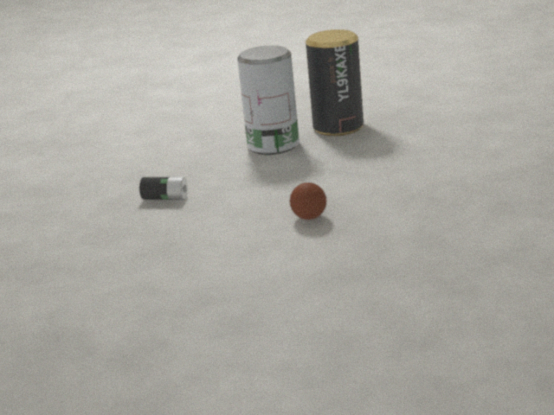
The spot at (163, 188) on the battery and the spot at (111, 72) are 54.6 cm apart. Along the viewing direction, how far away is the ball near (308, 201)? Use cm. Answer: 110.3
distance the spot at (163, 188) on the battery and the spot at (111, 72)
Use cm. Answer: 54.6
